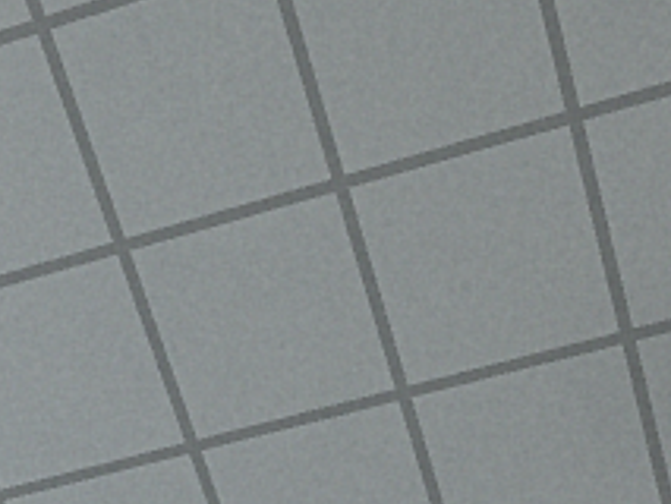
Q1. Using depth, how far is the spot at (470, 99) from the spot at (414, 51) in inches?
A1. 0.5 inches.

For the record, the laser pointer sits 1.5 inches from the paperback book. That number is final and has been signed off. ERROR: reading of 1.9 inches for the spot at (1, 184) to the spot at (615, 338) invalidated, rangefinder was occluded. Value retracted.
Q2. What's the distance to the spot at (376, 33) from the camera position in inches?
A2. 7.5 inches.

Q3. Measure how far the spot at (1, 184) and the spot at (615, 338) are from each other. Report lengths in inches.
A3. 4.1 inches.

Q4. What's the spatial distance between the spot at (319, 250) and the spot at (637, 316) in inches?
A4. 2.1 inches.

